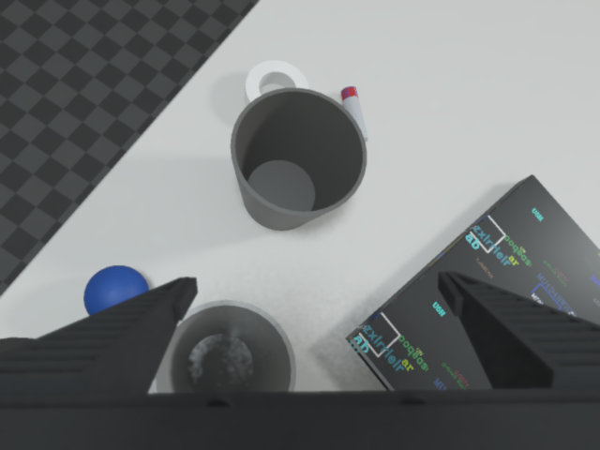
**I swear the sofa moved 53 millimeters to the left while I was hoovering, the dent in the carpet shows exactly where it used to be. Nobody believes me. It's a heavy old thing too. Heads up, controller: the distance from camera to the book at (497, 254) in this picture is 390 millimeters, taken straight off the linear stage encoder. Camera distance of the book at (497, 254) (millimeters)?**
390 millimeters

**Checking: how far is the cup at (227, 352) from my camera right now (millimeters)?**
345 millimeters

